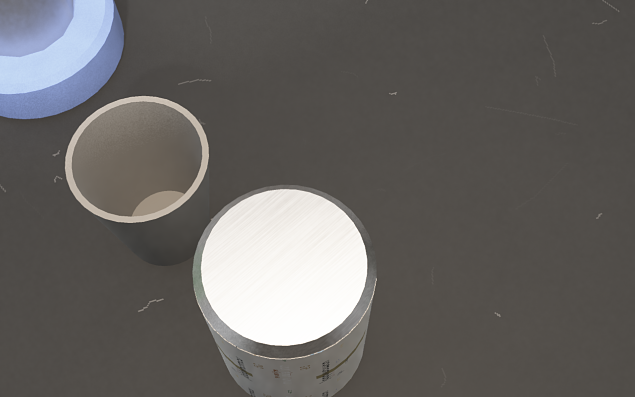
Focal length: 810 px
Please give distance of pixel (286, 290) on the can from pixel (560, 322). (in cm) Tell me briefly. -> Somewhere around 17.8 cm.
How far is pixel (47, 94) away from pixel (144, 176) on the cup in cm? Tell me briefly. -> Just about 7.8 cm.
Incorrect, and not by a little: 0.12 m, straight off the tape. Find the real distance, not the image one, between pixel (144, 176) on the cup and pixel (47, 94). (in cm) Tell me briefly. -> Straight line: 12 cm.
